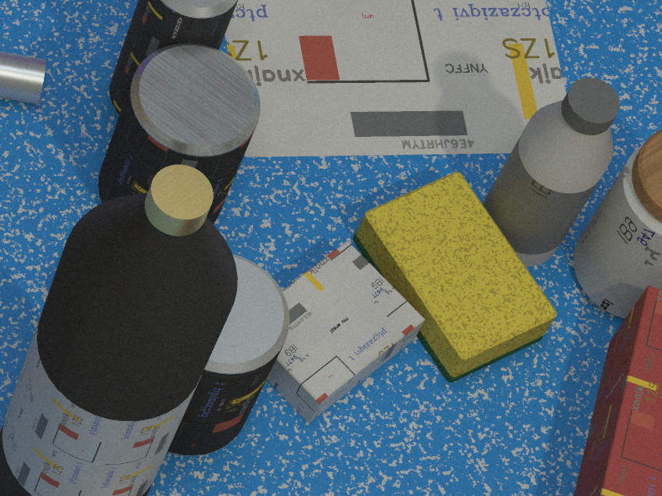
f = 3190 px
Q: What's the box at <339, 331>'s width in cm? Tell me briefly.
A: 9 centimeters wide.
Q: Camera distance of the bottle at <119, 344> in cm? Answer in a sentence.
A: It's 155 centimeters away.
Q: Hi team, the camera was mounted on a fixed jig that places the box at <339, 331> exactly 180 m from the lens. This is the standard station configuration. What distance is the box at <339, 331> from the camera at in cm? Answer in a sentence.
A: That 180 m doesn't fit this picture. I'd estimate 181 centimeters.
